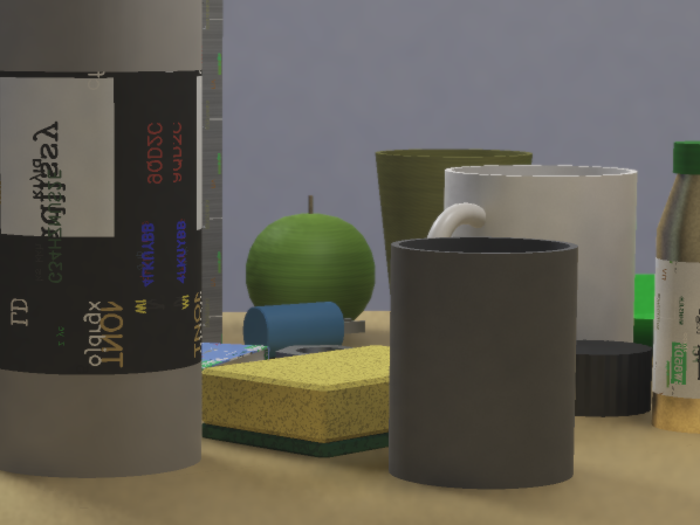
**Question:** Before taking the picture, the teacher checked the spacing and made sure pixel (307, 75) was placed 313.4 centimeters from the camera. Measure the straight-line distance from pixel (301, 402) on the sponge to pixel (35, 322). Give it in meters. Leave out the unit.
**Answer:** 0.099

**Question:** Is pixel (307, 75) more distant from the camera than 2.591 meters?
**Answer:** yes

